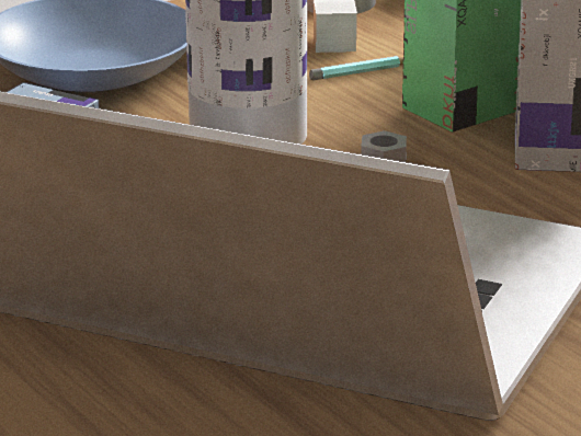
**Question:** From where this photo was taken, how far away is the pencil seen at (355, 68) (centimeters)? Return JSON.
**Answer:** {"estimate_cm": 163.7}

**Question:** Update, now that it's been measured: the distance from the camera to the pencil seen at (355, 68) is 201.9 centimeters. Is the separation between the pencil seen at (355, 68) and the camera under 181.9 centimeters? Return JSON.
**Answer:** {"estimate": false}

